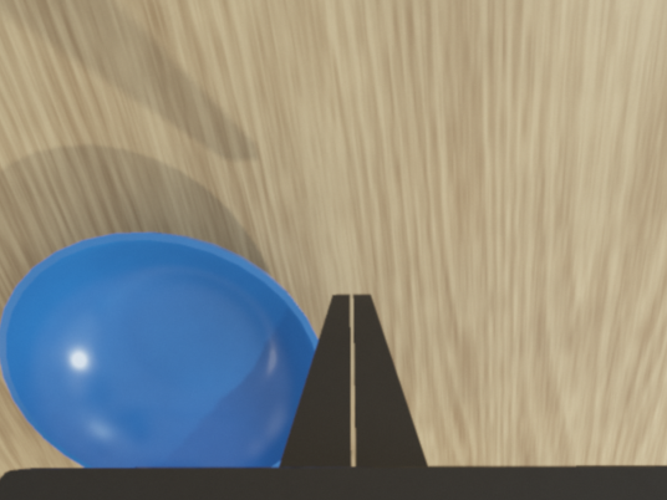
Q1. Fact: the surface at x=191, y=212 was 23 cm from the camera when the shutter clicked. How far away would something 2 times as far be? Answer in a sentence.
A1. That would be 46 cm.

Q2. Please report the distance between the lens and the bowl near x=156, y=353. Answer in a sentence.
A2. The bowl near x=156, y=353 has a depth from the camera of 26 cm.

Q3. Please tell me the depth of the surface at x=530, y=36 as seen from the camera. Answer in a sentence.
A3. The distance from the camera to the surface at x=530, y=36 is 20 cm.

